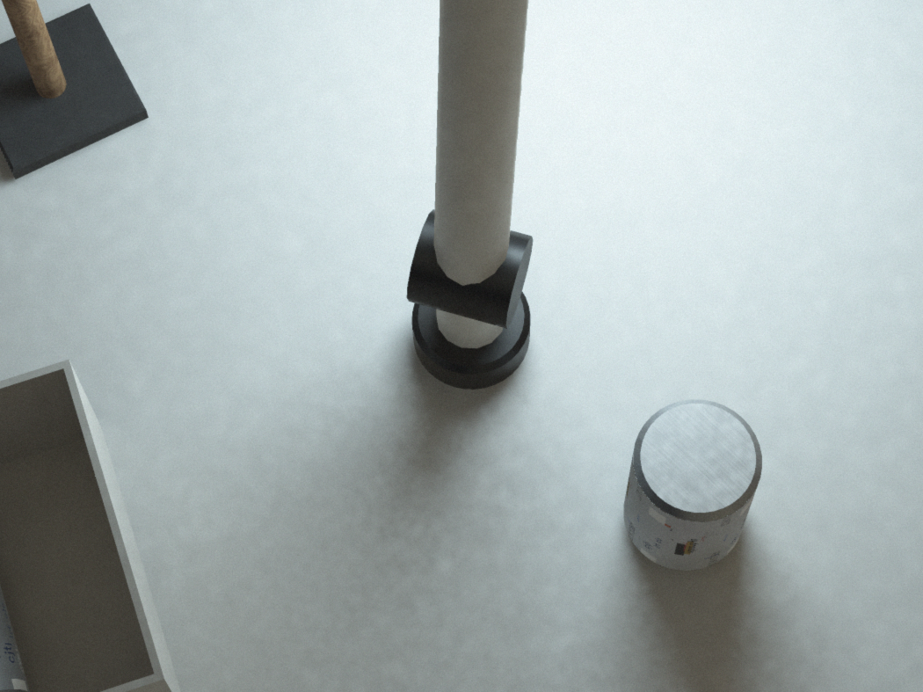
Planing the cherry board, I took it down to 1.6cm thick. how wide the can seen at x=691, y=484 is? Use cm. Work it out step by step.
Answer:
Distance: about 130.8 cm
Opposite edges: (629, 472), (753, 497)
Size in pixels = sqrt((753 - 629)^2 + (497 - 472)^2) = 126 px
Focal length: about 2290 px
Actual size = distance * size in pixels / focal length = 130.8 * 126 / 2290 = 7.2 cm
